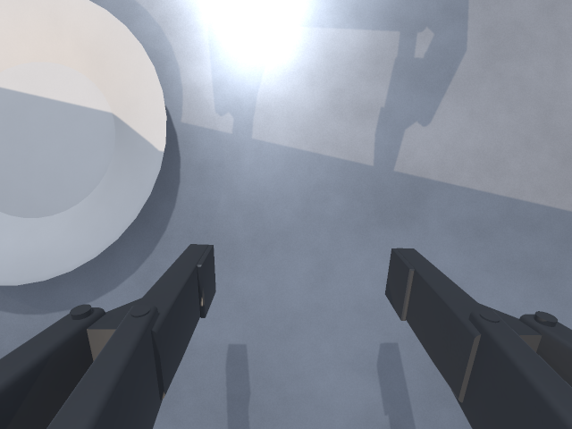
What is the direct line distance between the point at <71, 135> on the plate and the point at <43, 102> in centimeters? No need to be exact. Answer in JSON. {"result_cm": 3}
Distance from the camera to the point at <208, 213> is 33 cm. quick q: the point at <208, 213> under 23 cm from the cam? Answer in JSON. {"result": false}
